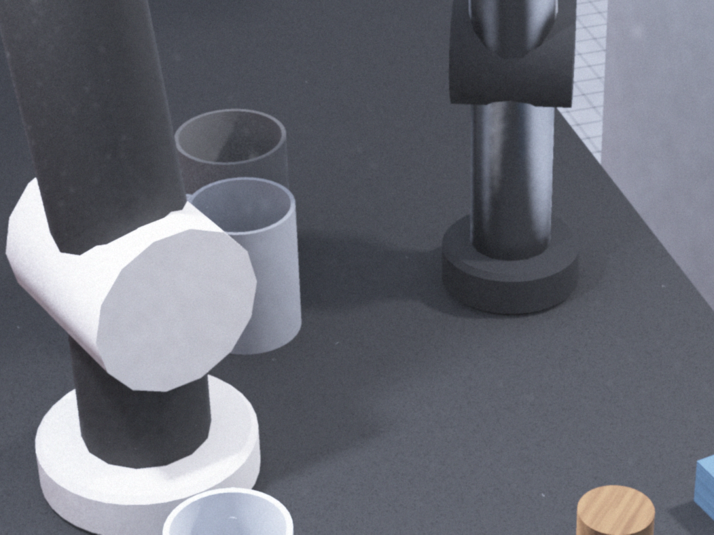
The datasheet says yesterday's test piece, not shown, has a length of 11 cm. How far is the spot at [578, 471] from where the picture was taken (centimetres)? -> 132.8 cm
